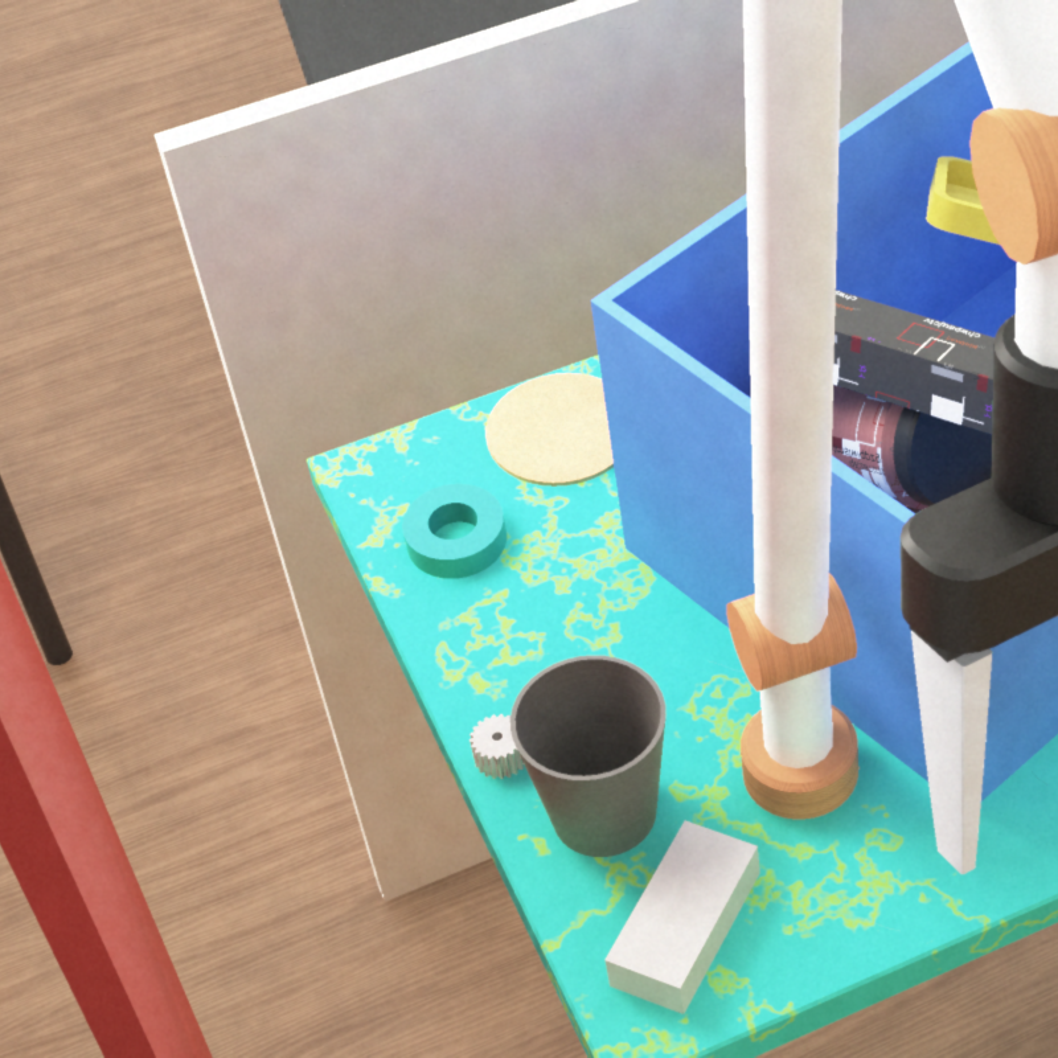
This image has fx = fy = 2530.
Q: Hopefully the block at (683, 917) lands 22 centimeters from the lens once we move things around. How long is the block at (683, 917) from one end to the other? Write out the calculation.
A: Distance ≈ 142.2 cm
Edges: (639, 997), (726, 836)
Size in the image = √((726 - 639)² + (997 - 836)²) = 183 px
True size = distance × size in the image / focal length = 142.2 × 183 / 2530 = 10.3 cm
